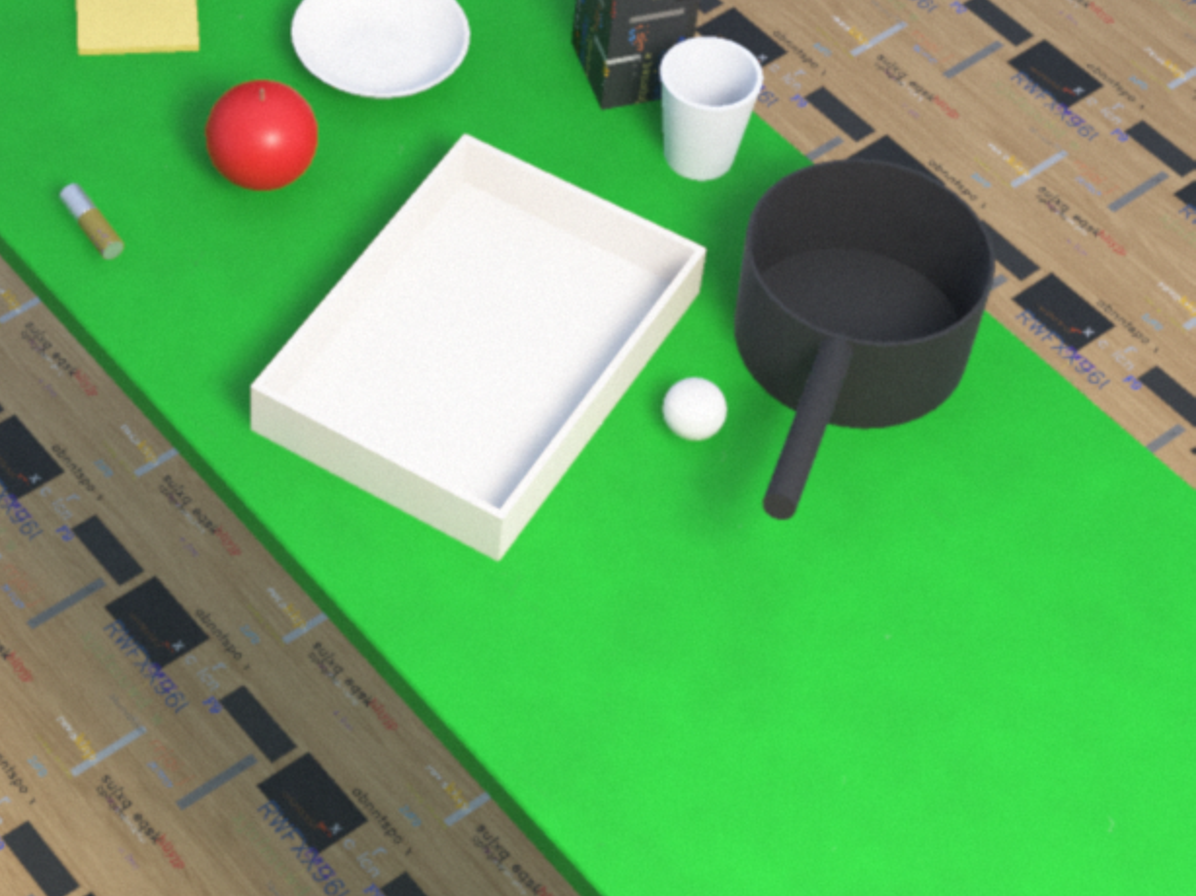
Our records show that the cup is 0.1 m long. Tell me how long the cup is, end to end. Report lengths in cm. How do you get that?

Actual span ≈ 10.0 cm (given)
There's nothing to calculate: the length is 10.0 cm.
